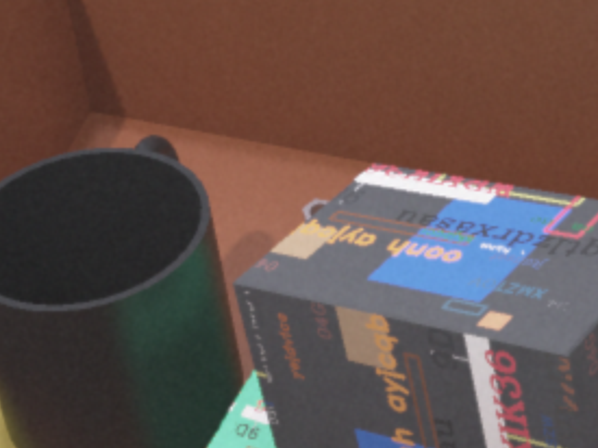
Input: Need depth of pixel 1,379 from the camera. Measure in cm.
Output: It's about 71.5 cm away.
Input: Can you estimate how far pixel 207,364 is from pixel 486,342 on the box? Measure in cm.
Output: About 16.7 cm, straight-line.
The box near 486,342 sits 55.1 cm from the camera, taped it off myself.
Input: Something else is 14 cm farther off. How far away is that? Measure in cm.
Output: Going by the figure you gave, it's 69.1 cm.
